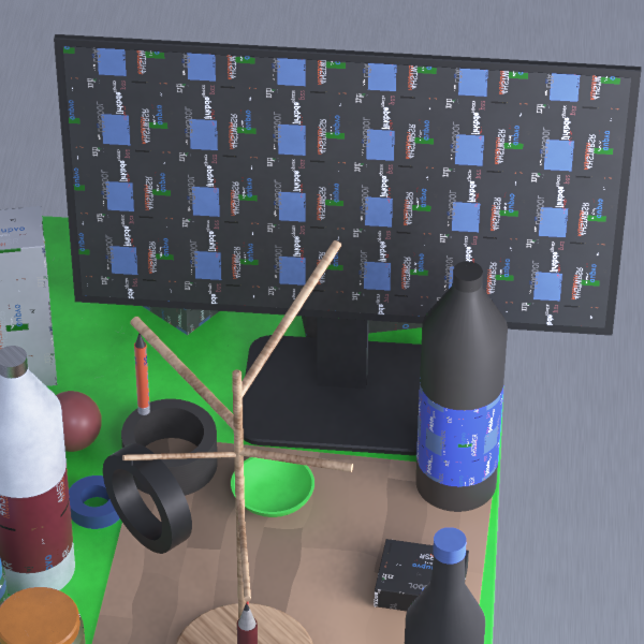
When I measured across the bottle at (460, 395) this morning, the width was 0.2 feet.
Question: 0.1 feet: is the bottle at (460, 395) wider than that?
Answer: yes

